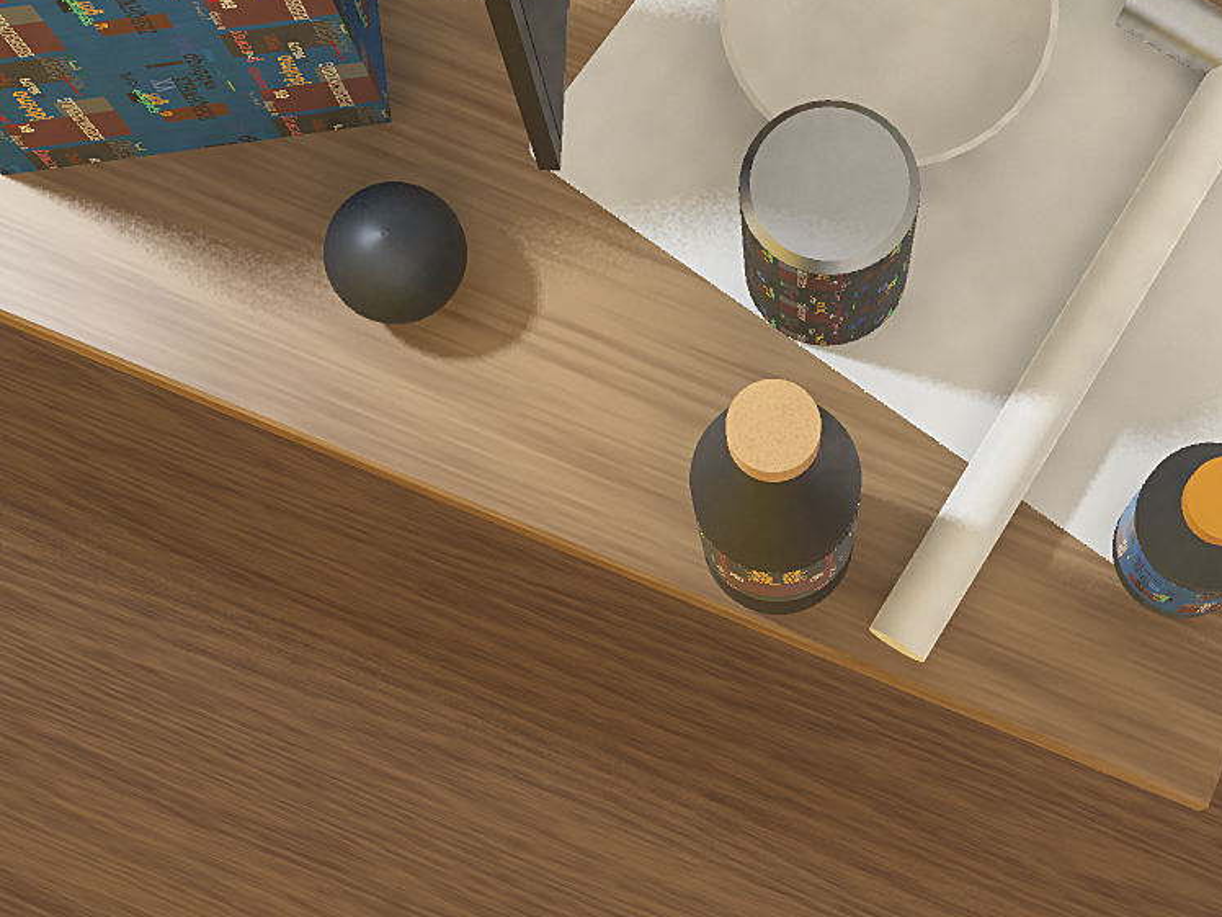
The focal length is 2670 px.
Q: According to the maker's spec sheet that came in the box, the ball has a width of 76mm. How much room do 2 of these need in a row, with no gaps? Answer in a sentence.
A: That comes to 152mm.
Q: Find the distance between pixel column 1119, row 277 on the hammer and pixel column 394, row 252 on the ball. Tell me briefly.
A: Straight line: 393mm.
